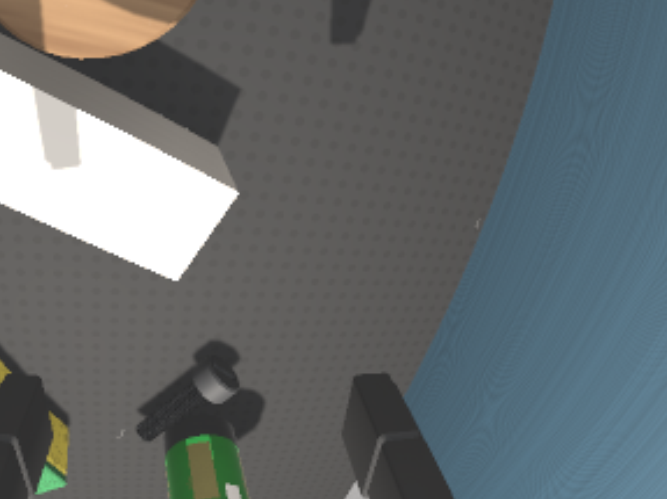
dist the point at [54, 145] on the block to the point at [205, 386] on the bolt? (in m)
Estimated: 0.141 m.
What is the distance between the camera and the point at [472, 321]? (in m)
The point at [472, 321] sits about 0.714 m away.
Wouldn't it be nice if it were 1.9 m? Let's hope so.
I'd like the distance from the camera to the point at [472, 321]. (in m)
It's about 0.714 m away.
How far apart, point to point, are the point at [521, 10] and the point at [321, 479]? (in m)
The distance is about 0.321 m.
